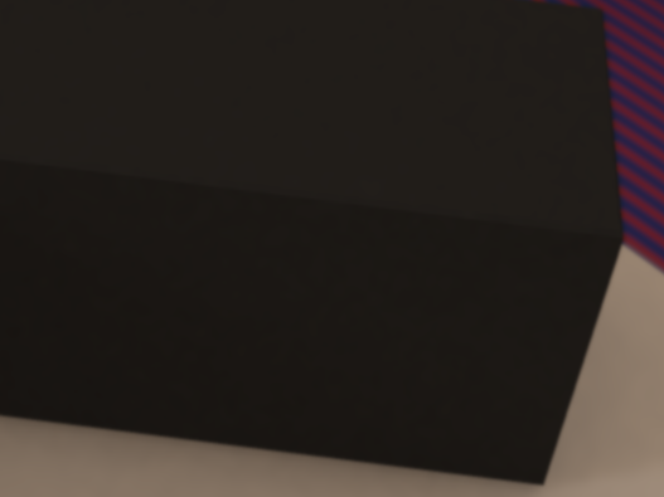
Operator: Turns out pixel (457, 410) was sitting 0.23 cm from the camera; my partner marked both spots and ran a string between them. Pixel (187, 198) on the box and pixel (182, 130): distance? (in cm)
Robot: about 1.2 cm
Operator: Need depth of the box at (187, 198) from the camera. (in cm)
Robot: about 27.3 cm
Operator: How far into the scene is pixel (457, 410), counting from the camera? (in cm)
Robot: It looks closer to 30.3 cm, so I'd double-check that 0.23 cm.
